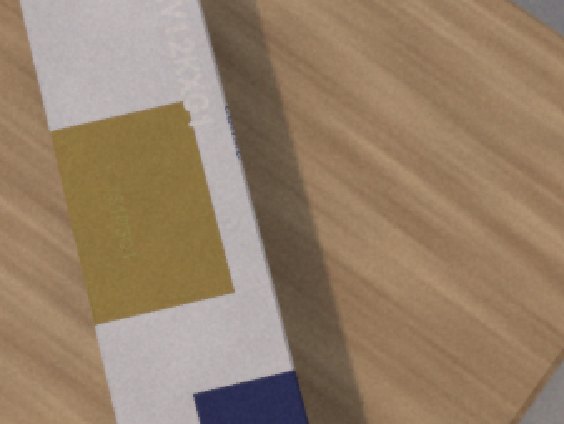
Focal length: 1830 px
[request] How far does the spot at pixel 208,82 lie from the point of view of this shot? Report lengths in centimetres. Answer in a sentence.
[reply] I'd estimate 44.9 centimeters.
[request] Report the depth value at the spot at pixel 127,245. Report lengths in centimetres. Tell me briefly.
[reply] About 43.7 centimeters.
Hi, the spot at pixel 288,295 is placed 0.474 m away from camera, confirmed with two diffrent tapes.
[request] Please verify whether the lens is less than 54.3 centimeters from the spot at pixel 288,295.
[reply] yes
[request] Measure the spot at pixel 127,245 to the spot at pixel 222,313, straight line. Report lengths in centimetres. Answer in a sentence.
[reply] It comes to 2.8 centimeters.
